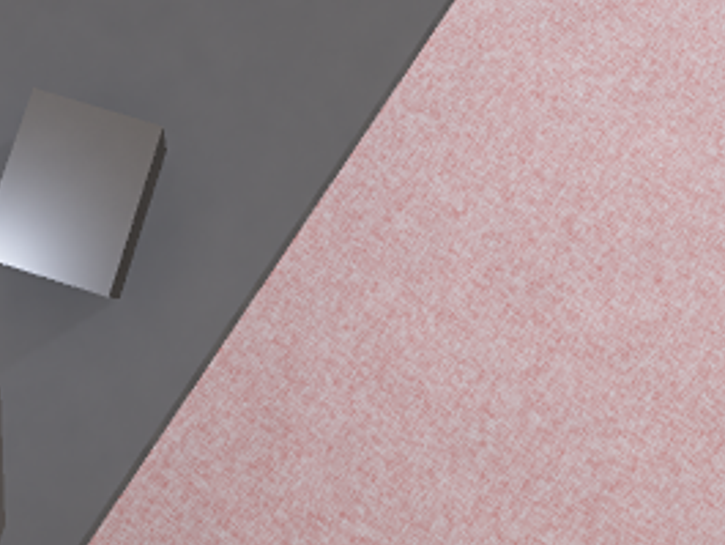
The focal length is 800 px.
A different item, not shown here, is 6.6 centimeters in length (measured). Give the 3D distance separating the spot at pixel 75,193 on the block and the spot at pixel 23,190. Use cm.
1.2
